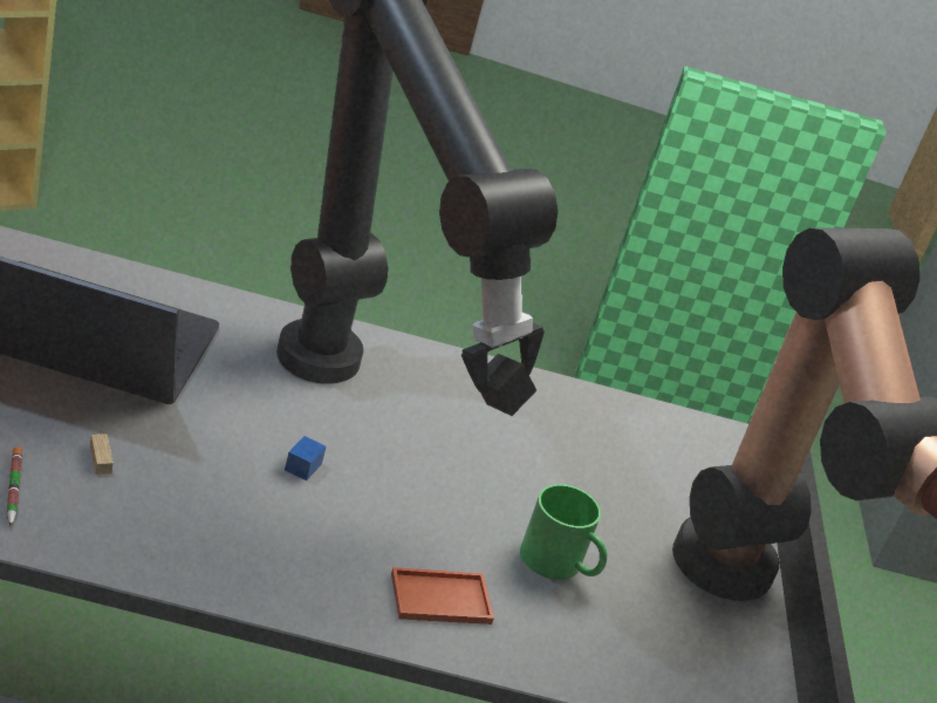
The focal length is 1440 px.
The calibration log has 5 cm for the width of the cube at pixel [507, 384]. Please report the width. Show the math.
Real size ≈ 5.0 cm, as given
So the width is 5.0 cm.
